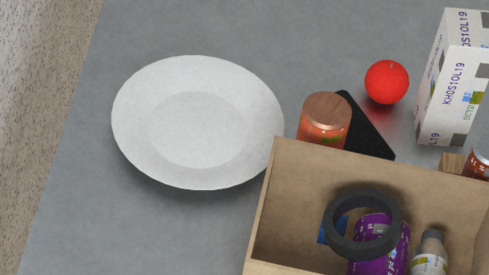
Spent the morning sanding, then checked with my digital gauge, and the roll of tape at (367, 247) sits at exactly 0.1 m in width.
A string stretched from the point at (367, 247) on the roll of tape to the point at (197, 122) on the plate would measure 0.35 m.
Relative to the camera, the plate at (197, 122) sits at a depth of 1.8 m.
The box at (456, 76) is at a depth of 1.71 m.
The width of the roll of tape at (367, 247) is 0.1 m.
